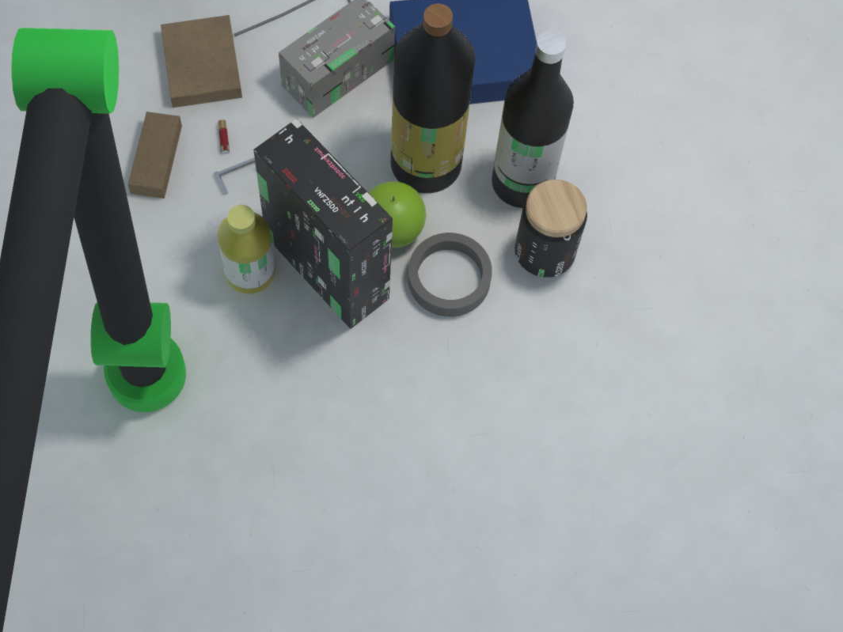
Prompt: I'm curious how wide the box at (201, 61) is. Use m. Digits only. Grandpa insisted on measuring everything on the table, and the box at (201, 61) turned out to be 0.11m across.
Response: 0.11

